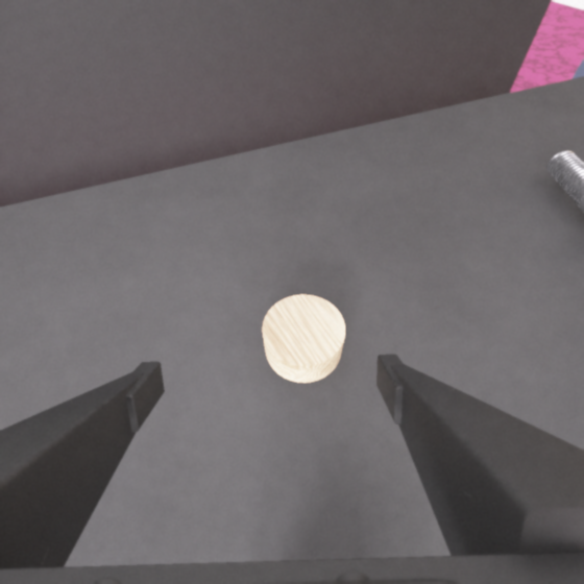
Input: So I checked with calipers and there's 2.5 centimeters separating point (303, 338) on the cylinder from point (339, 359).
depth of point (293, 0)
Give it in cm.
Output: 32.4 centimeters
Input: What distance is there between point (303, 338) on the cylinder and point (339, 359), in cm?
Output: 2.5 centimeters
